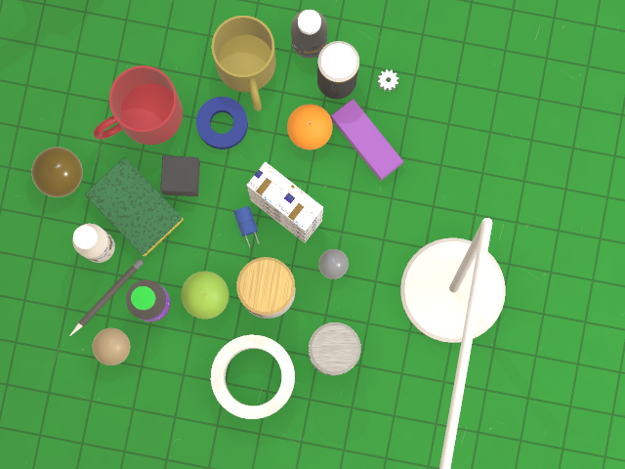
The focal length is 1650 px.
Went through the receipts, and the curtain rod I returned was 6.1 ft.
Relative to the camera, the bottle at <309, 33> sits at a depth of 6.9 ft.
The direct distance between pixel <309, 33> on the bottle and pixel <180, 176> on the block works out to 0.8 ft.
